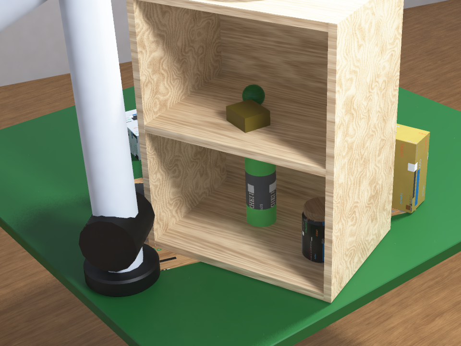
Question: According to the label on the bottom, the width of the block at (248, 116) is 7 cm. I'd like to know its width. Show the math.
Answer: Real size = 7.0 cm, as given
Answer: 7.0 cm
